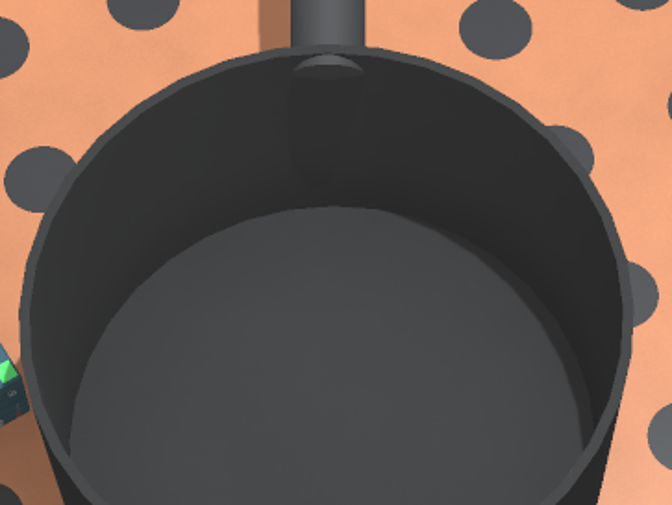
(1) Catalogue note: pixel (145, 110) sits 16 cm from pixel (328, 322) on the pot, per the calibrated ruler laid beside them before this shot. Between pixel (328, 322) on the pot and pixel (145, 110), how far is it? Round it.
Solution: 16 cm
